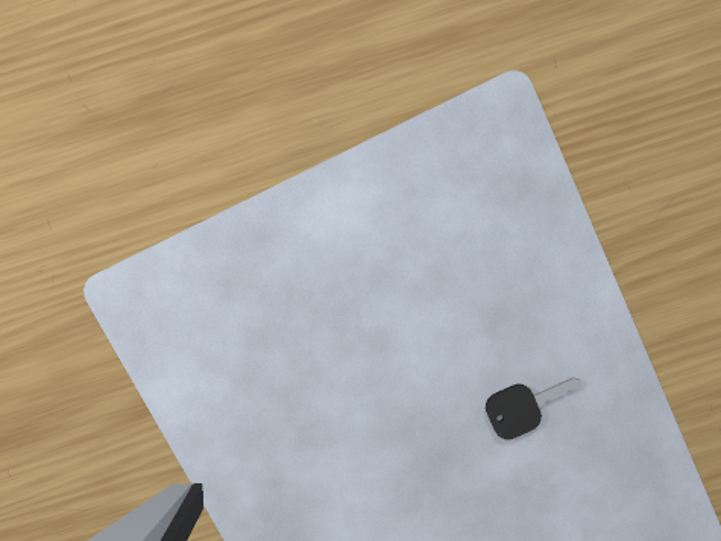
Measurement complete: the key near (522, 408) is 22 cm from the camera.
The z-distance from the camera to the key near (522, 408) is 22 cm.
